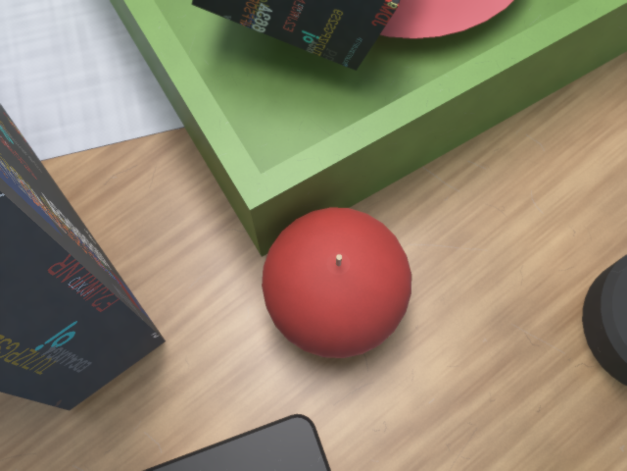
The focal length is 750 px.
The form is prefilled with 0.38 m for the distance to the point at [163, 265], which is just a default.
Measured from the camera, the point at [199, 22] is 0.447 m away.
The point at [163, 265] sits 0.404 m from the camera.
